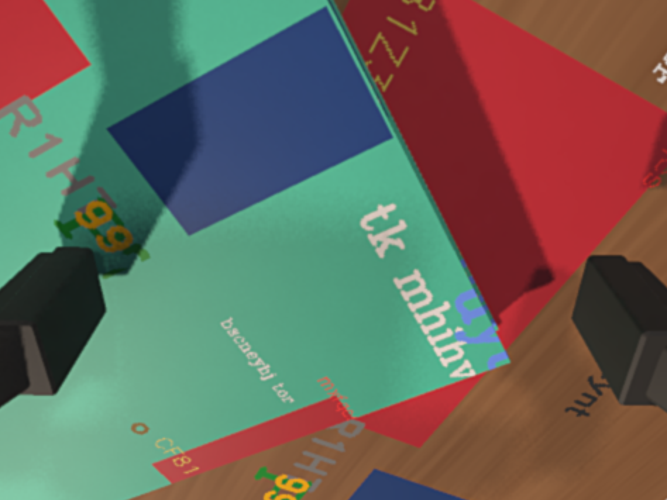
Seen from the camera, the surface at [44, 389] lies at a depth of 8.6cm.
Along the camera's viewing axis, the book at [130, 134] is 8.9cm out.
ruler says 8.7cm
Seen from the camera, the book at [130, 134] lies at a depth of 8.7cm.
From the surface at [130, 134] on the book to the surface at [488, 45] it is 6cm.
